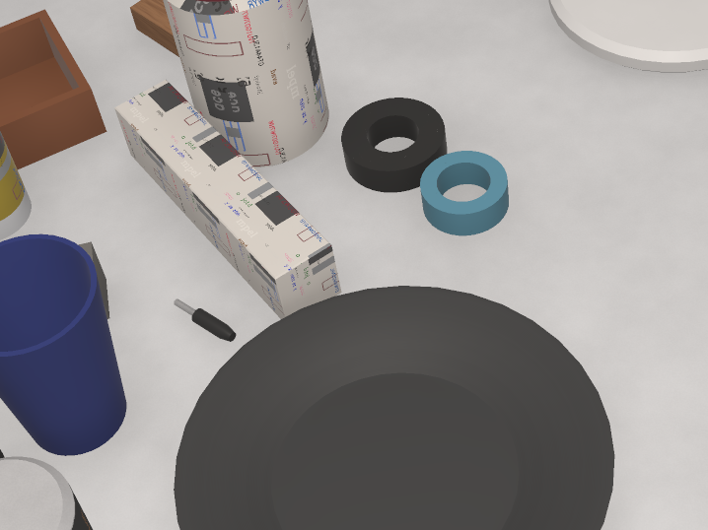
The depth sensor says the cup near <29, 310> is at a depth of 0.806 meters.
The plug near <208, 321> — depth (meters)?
0.854
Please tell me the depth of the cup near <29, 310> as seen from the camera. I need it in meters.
0.806
